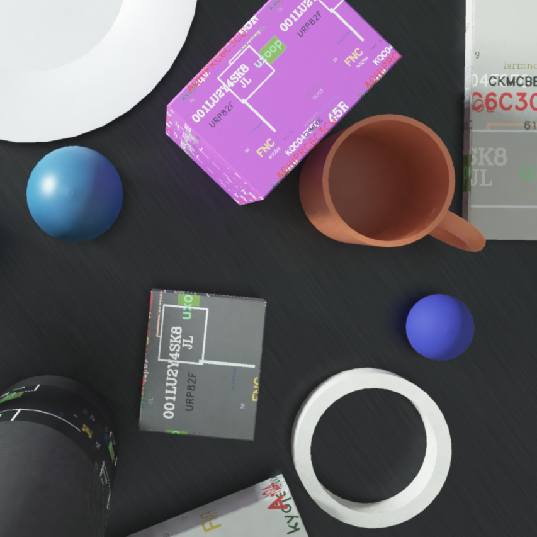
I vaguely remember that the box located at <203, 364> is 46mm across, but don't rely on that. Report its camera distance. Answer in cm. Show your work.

Real size ≈ 6.9 cm
Edges: (145, 359), (260, 370)
Apparent size = √((260 - 145)² + (370 - 359)²) = 116 px
Focal length ≈ 1090 px
Distance from the camera = focal length · real size / apparent size = 1090 · 6.9 / 116 = 64.8 cm
